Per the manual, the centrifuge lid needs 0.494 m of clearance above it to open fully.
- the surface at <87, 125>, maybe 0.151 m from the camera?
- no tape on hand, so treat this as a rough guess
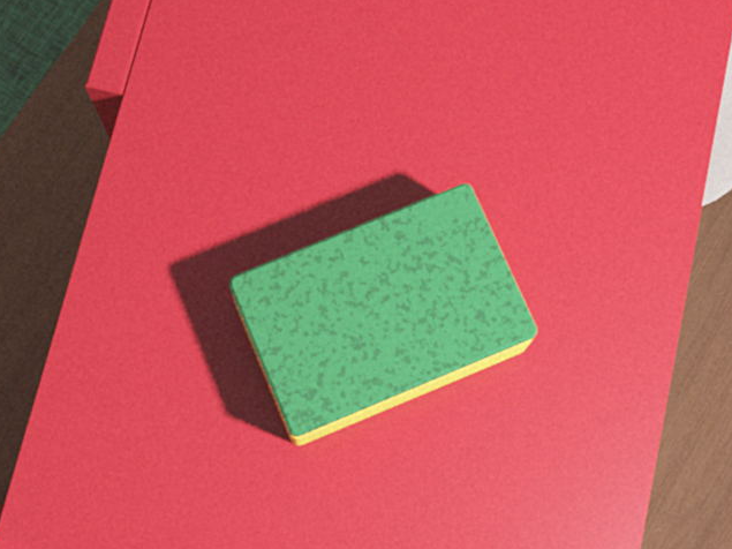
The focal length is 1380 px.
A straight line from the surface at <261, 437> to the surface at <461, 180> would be 0.116 m long.
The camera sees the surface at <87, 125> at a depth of 1.165 m.
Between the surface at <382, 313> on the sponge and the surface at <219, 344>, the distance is 0.063 m.
